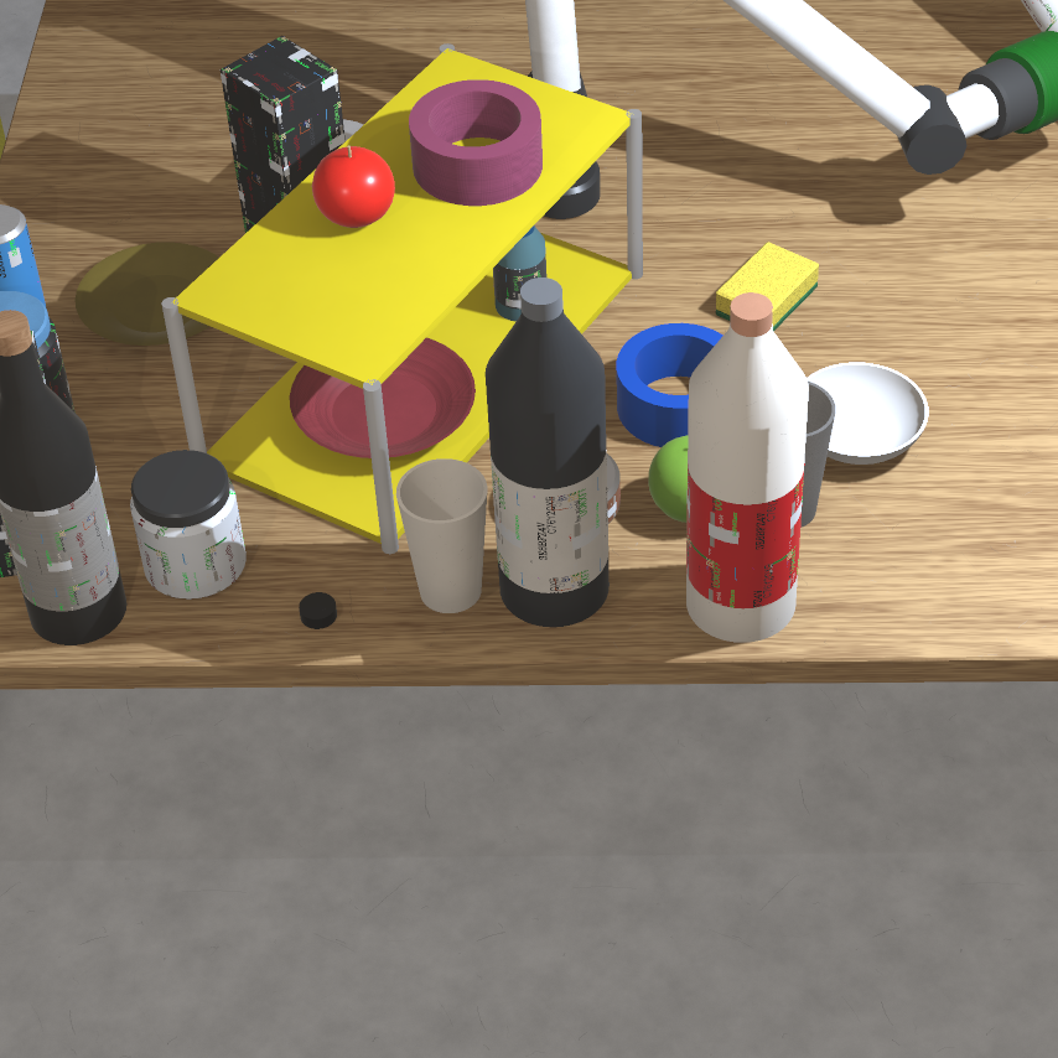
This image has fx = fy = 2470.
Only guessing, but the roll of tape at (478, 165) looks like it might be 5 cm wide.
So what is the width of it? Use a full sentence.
Edge to edge, the roll of tape at (478, 165) spans 11 cm.
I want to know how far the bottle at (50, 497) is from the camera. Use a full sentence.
The bottle at (50, 497) sits 182 cm from the camera.
